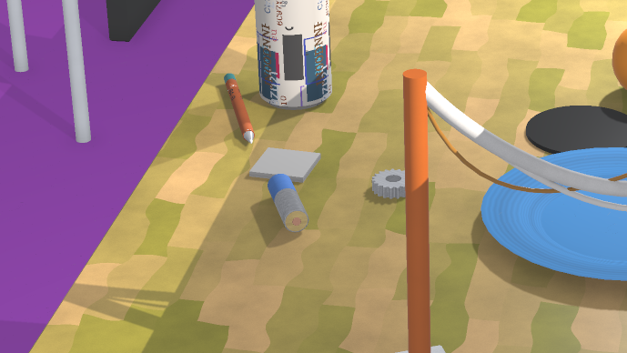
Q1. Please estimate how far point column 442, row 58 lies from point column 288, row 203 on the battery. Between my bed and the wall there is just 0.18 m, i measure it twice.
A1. 0.4 m

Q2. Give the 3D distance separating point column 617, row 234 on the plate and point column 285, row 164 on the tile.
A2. 0.3 m

